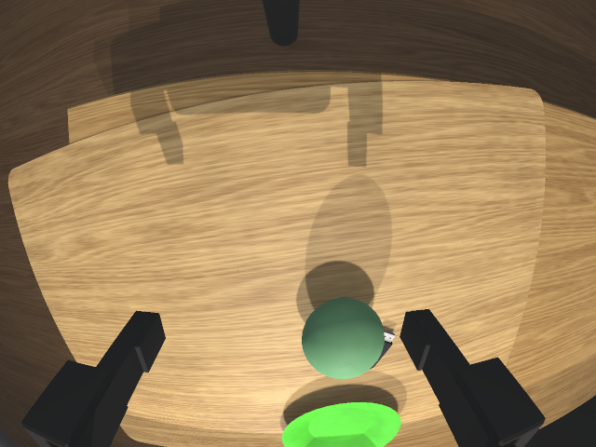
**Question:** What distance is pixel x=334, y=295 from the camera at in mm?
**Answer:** 244 mm

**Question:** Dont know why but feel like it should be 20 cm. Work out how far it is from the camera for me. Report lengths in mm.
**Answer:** 244 mm

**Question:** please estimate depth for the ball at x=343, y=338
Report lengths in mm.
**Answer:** 188 mm

